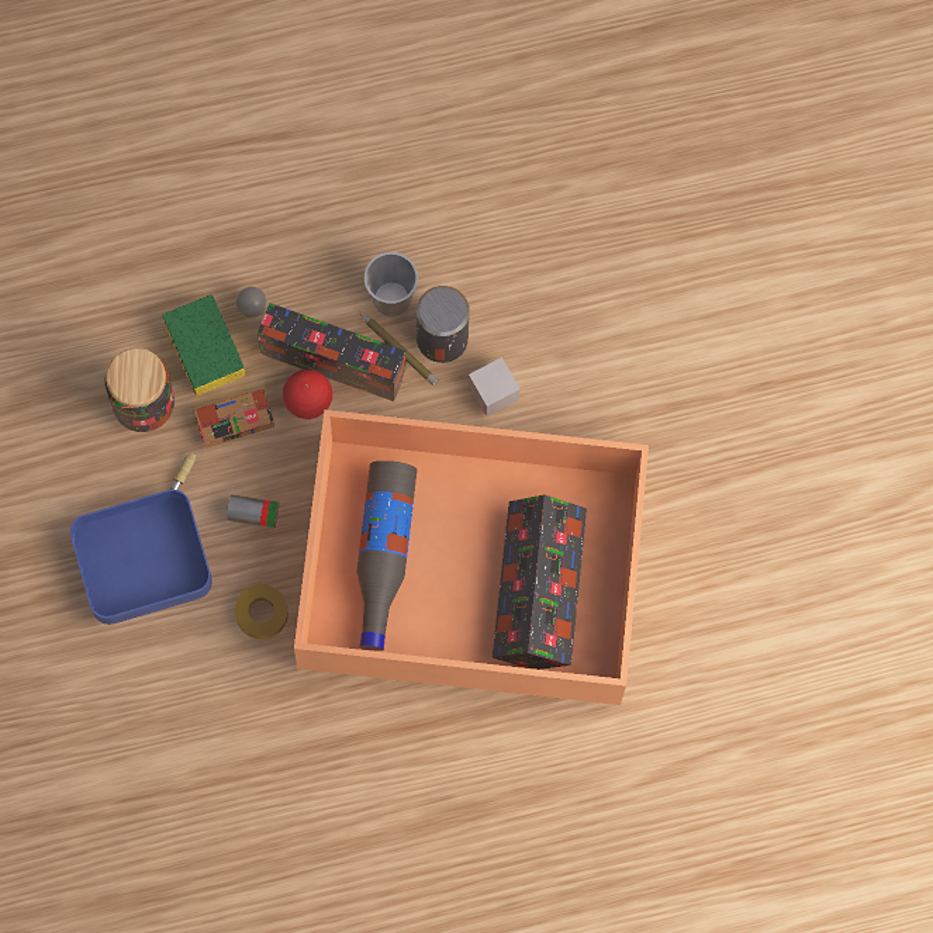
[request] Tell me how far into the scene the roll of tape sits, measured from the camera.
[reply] ~13.2 feet
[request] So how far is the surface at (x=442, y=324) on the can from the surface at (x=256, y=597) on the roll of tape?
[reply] ~1.3 feet
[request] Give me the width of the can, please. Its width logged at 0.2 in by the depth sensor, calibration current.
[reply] I think there's been a mix-up: it looks like 0.2 feet, not 0.2 in.
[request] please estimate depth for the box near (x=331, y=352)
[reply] ~13.2 feet
